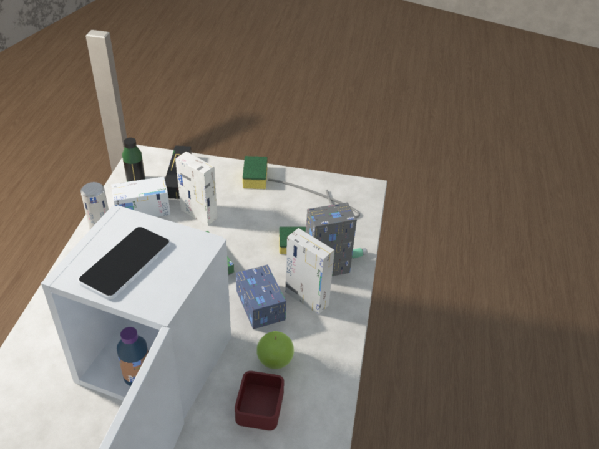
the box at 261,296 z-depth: 140 cm
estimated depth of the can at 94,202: 152 cm
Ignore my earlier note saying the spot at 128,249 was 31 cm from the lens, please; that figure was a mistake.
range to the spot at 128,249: 116 cm
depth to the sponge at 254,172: 175 cm
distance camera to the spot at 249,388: 130 cm
